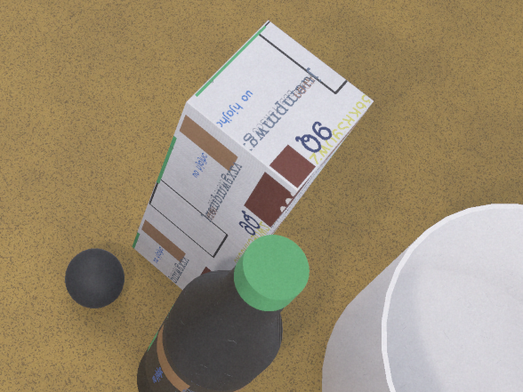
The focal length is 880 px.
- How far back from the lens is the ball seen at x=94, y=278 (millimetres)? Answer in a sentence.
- The camera is 567 millimetres from the ball seen at x=94, y=278.
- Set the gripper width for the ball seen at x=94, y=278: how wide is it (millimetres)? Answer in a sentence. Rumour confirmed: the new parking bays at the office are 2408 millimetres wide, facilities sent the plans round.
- I'd say 38 millimetres.
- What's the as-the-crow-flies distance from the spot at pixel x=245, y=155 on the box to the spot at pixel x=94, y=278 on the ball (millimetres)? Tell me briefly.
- 177 millimetres
